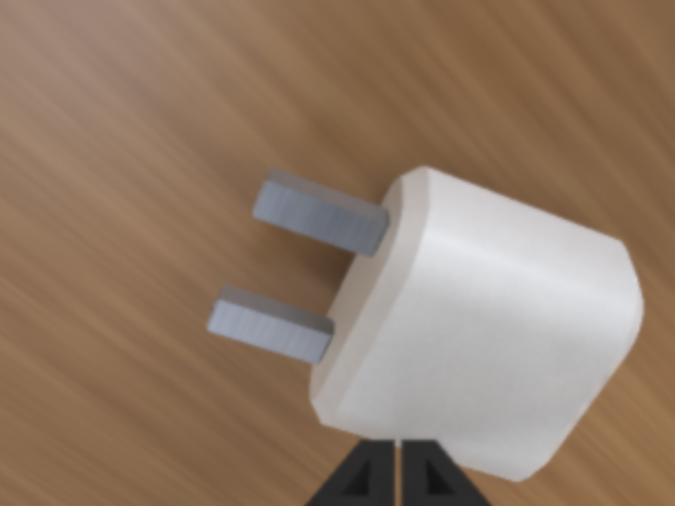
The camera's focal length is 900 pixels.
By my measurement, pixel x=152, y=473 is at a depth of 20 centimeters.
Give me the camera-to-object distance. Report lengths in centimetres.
20
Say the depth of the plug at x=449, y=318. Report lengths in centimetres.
13.6
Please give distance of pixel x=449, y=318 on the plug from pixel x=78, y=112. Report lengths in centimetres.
7
